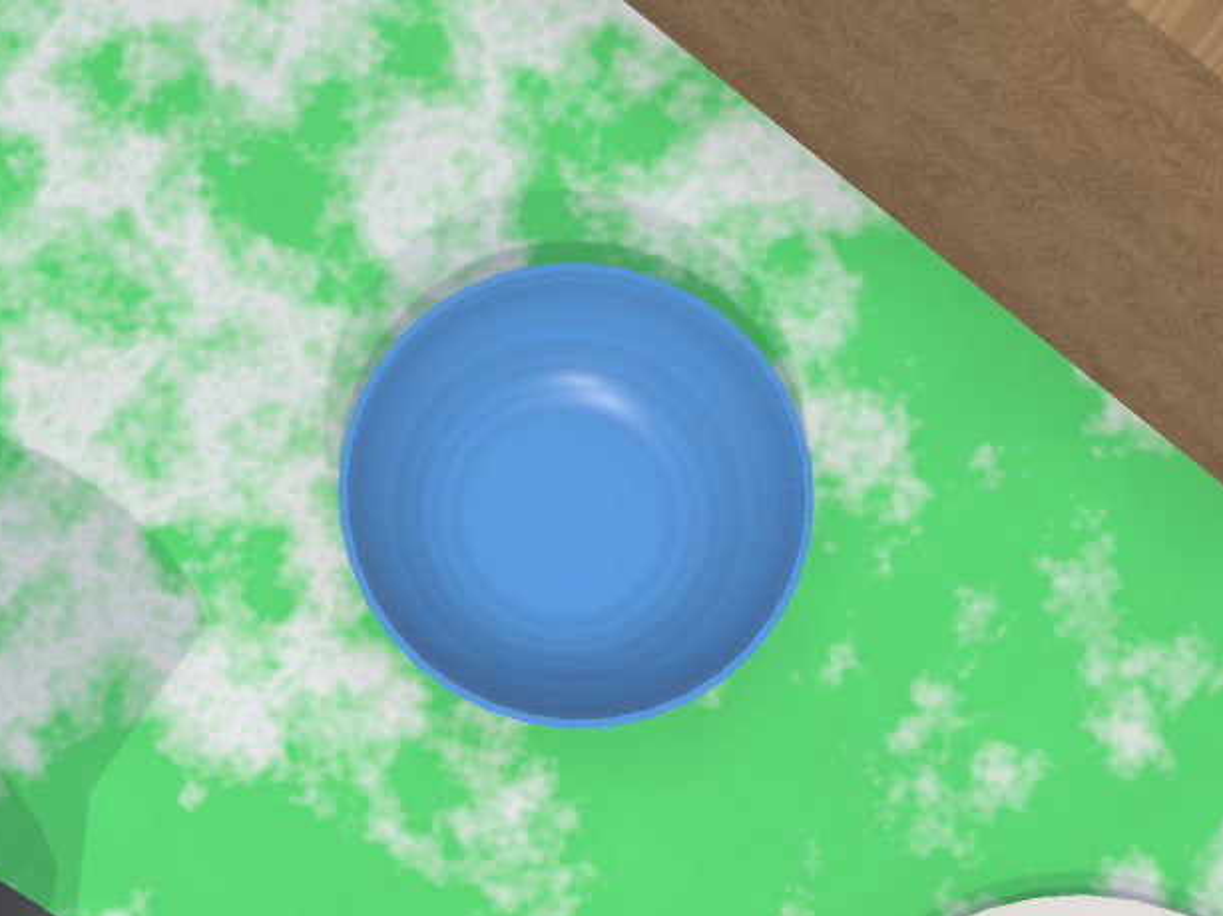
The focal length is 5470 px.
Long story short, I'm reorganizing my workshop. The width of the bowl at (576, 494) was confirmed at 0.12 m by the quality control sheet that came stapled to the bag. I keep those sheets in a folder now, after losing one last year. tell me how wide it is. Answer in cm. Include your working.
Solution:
Real size ≈ 12.0 cm (as stated)
So the width is 12.0 cm.
